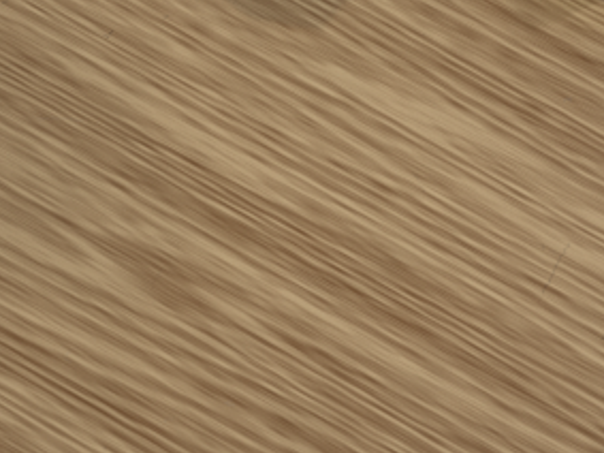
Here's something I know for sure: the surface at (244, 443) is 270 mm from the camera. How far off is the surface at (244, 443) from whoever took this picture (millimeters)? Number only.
270
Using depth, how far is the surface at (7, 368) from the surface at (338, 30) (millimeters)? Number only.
137
